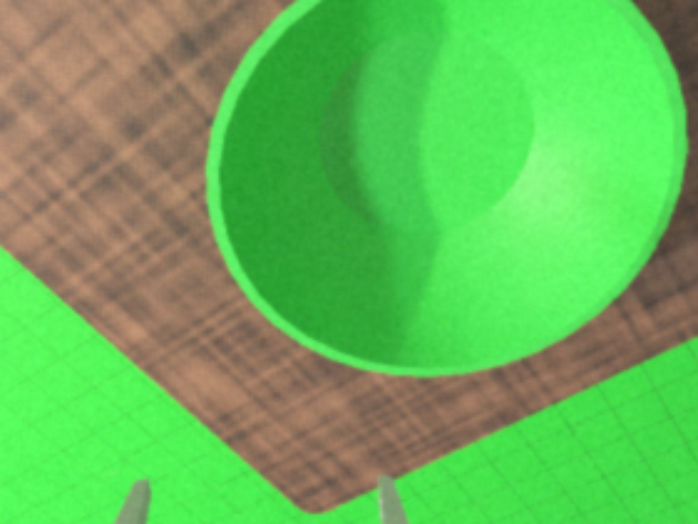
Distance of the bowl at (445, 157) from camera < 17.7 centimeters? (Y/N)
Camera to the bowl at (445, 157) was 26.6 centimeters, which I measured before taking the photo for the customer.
N
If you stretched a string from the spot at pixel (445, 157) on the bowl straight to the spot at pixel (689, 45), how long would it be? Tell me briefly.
Straight line: 8.7 centimeters.
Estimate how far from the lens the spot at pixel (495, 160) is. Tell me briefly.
26.7 centimeters from the camera.
